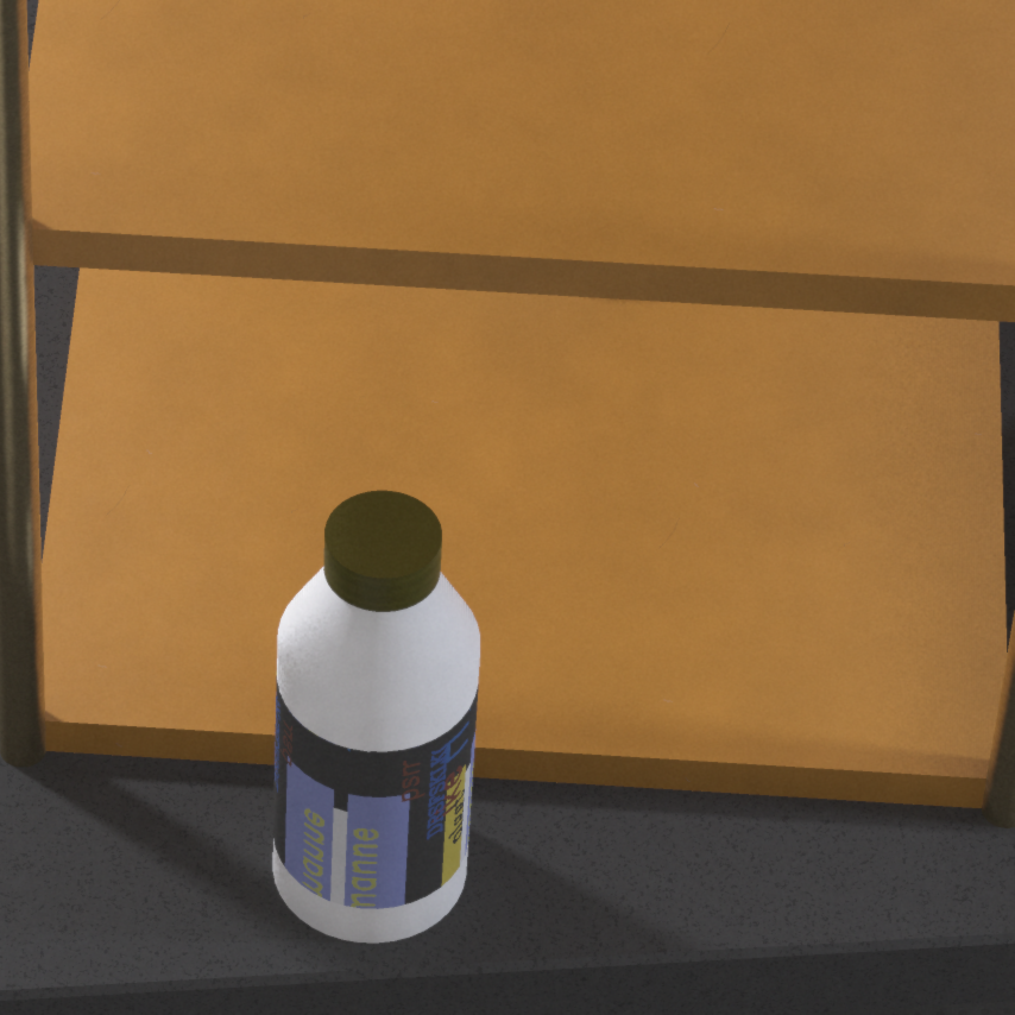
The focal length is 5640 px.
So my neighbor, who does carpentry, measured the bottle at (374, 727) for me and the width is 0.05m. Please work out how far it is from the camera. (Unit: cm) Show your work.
Actual size ≈ 5.0 cm (as stated)
Edge pixels: (276, 713), (476, 719)
Apparent size = √((476 - 276)² + (719 - 713)²) = 200 px
Depth = focal length · actual size / apparent size = 5640 · 5.0 / 200 = 141.0 cm
